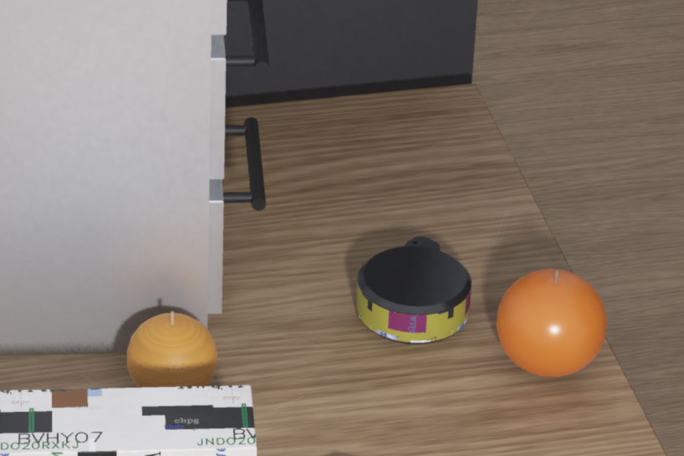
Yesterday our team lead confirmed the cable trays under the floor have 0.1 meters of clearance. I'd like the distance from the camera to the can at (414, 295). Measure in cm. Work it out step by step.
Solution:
Actual size ≈ 8.3 cm
Opposite edges: (357, 290), (469, 299)
Size in pixels = √((469 − 357)² + (299 − 290)²) = 112 px
Focal length ≈ 2930 px
Distance from the camera = focal length × actual size ÷ size in pixels = 2930 × 8.3 ÷ 112 = 217.1 cm
